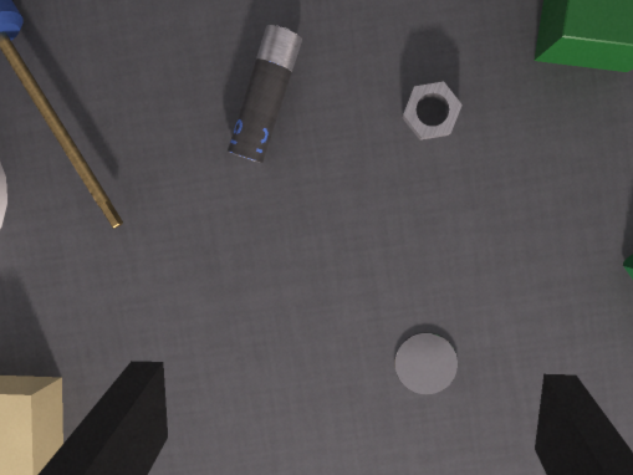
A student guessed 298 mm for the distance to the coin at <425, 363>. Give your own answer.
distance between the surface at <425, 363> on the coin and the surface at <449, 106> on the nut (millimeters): 101
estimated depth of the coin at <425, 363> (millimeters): 240
